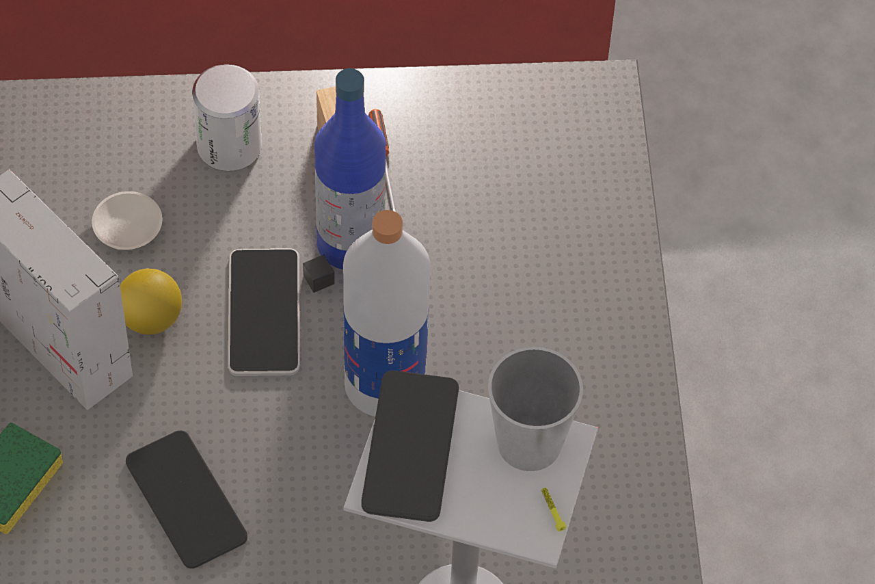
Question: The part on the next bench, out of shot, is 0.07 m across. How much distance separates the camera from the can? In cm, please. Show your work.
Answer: Physical size ~ 7.3 cm
Endpoints: (194, 120), (260, 115)
Size in the image = sqrt((260 - 194)**2 + (120 - 115)**2) = 66 px
Focal length ~ 2640 px
Depth = focal length * physical size / size in the image = 2640 * 7.3 / 66 = 292.0 cm
